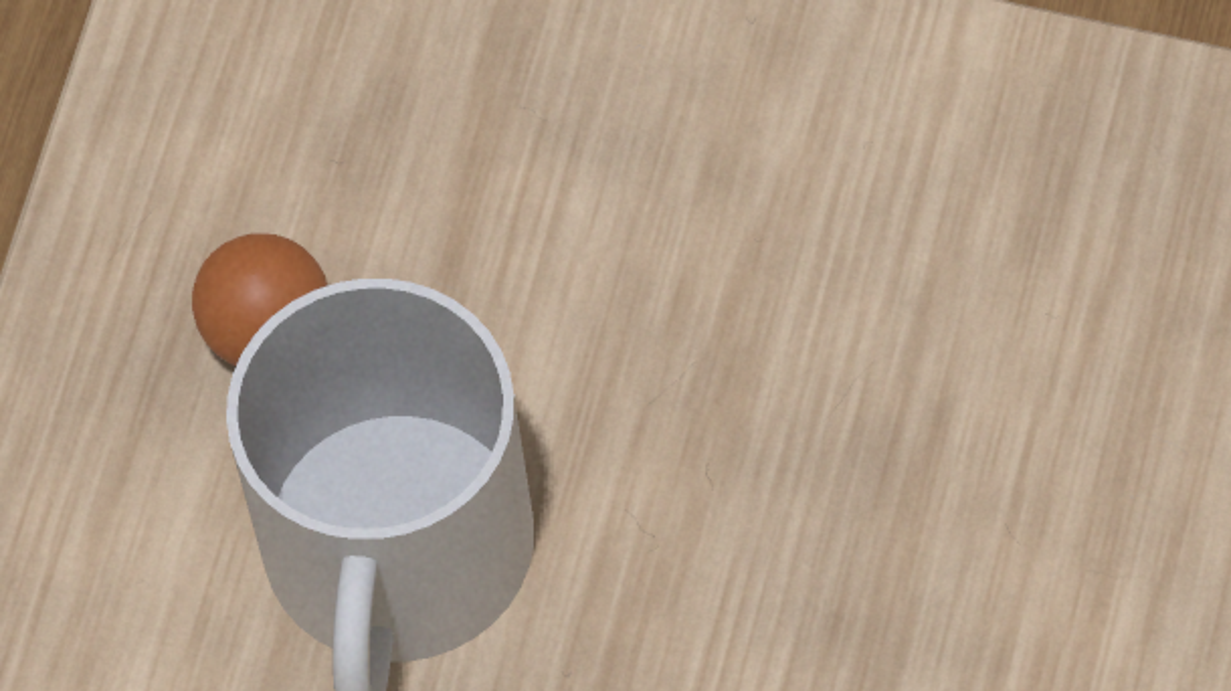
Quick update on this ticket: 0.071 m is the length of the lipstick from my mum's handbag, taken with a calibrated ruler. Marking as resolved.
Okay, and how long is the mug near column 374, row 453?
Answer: approx. 0.11 m
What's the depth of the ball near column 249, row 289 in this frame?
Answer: approx. 1.56 m
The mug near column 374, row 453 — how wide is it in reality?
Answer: approx. 0.08 m
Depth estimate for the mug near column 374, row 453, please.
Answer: approx. 1.58 m
